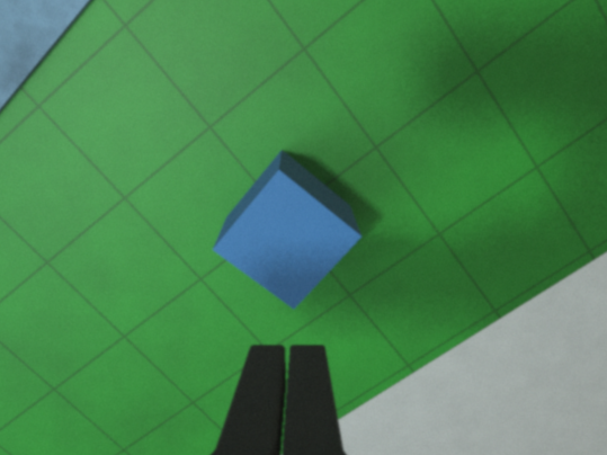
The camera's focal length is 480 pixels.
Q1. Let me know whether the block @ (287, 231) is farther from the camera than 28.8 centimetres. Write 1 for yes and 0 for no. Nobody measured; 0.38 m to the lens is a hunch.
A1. 0

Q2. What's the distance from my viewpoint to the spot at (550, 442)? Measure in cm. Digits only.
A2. 131.3

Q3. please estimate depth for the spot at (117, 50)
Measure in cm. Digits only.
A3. 17.8

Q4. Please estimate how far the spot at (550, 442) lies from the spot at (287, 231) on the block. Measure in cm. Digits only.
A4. 145

